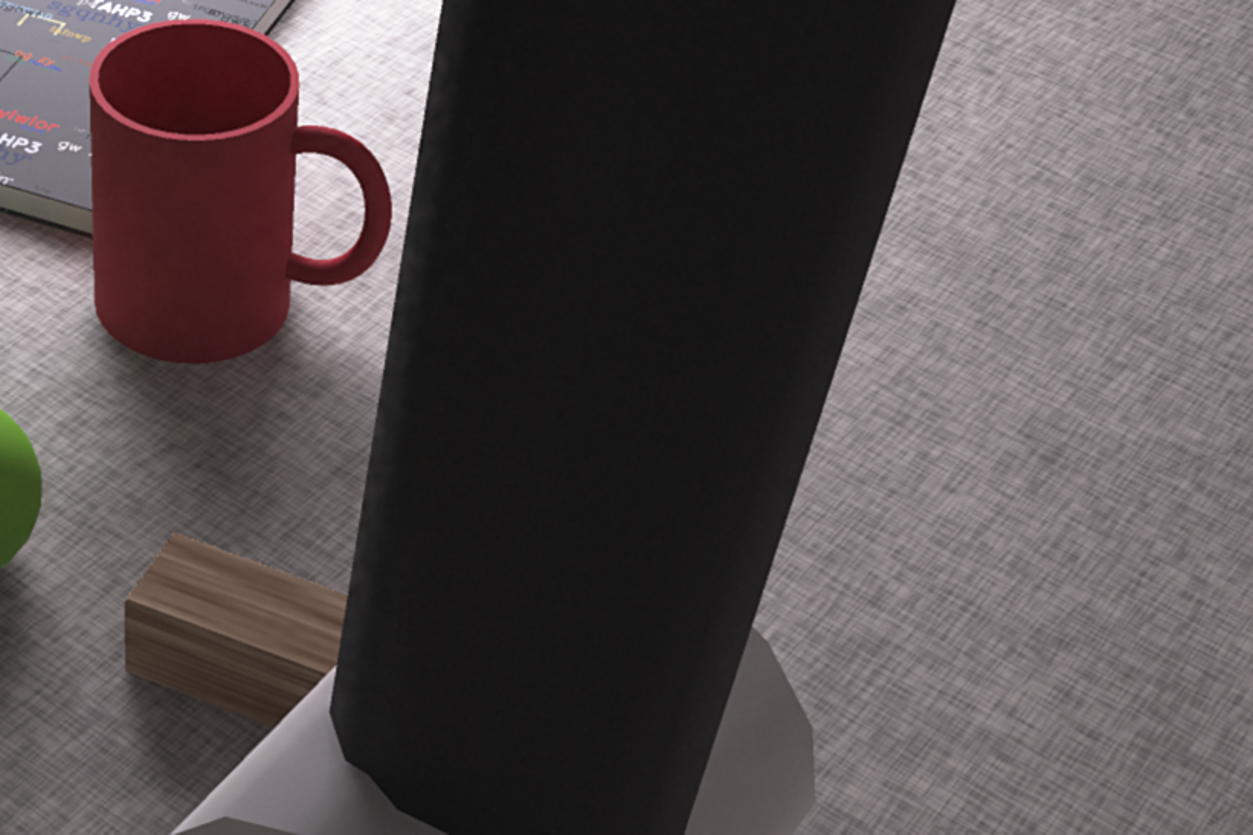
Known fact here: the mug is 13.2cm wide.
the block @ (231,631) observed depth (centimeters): 97.8
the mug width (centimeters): 13.2
